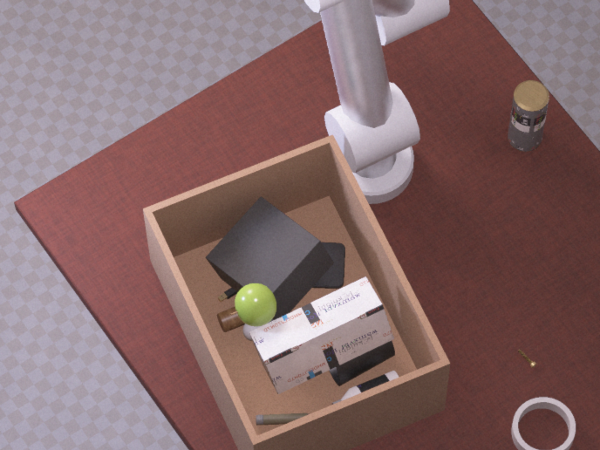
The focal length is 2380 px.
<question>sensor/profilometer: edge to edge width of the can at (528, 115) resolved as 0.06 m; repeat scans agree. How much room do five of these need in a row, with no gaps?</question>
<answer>0.3 m</answer>
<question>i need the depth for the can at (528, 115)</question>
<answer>approx. 4.18 m</answer>
